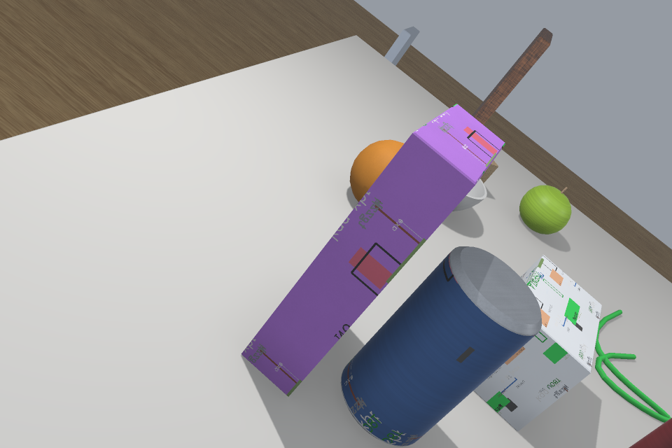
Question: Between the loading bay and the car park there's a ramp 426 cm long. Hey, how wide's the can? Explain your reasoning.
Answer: Depth ≈ 37.2 cm
Endpoints: (398, 309), (476, 387)
Size in the image = √((476 - 398)² + (387 - 309)²) = 110 px
Focal length ≈ 630 px
True size = depth · size in the image / focal length = 37.2 · 110 / 630 = 6.5 cm
